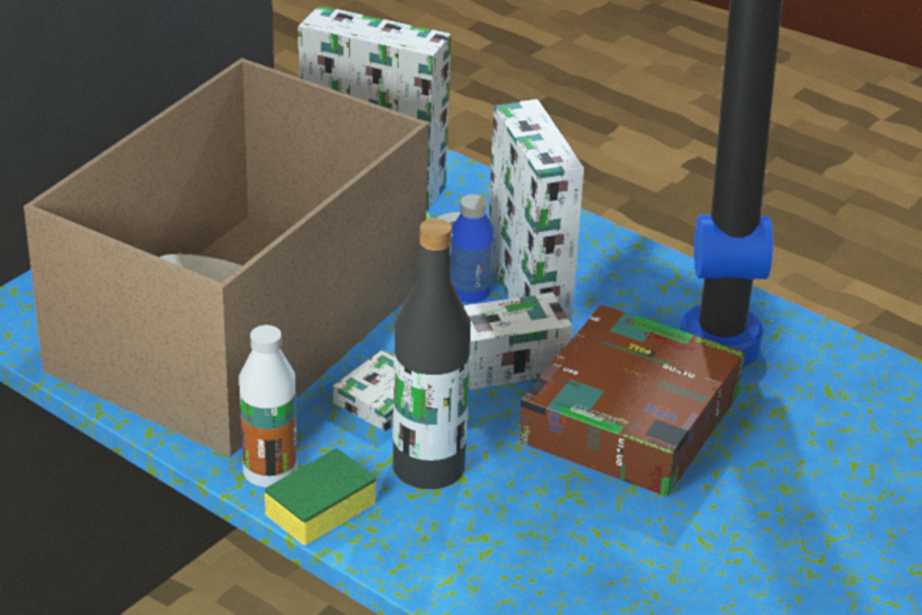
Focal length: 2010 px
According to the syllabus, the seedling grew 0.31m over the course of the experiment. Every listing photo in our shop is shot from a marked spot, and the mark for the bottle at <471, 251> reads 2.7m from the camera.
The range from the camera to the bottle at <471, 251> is 2.7m.
